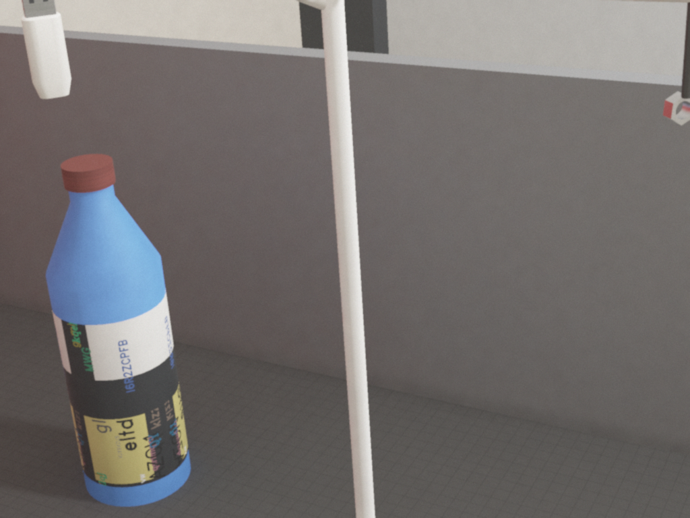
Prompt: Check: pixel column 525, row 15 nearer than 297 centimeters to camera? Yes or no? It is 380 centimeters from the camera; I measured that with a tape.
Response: no

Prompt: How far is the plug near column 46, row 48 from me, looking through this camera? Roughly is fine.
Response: 44 centimeters

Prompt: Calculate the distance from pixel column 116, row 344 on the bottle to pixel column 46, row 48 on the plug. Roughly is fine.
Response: 27 centimeters

